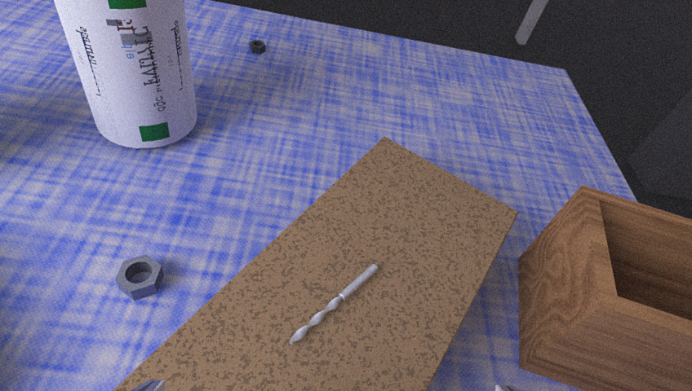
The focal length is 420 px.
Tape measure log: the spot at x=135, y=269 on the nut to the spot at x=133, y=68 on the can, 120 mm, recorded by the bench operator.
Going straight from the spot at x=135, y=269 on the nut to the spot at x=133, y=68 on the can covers 120 mm.
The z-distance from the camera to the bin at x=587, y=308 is 197 mm.
